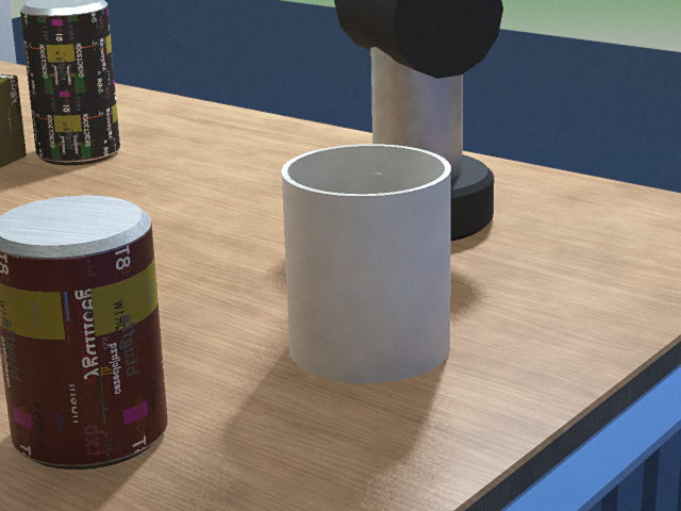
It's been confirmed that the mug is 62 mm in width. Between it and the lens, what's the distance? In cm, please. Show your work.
Physical size ≈ 6.2 cm (your figure)
Edge pixels: (285, 263), (449, 263)
Size in the image = 449 - 285 = 164 px
Focal length ≈ 1370 px
Distance = focal length · physical size / size in the image = 1370 · 6.2 / 164 = 51.8 cm
